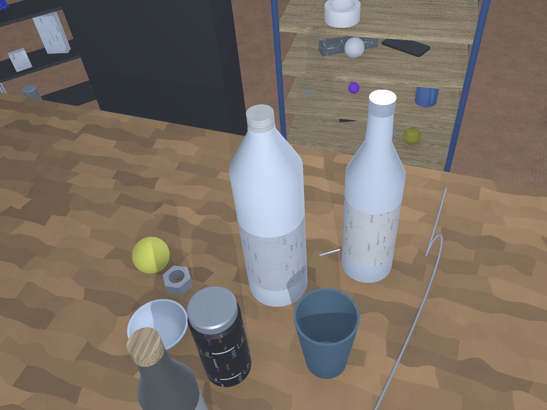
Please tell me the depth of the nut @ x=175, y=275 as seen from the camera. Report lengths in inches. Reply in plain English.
I'd estimate 30.8 inches.

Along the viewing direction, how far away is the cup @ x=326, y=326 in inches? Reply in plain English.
The camera is 26.5 inches from the cup @ x=326, y=326.

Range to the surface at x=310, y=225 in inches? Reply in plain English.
Looks like 33.3 inches.

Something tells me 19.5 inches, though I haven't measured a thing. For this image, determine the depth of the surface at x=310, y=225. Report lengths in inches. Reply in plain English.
About 33.3 inches from the camera.

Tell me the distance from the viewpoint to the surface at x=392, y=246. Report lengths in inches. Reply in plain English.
Estimated at 28.4 inches.

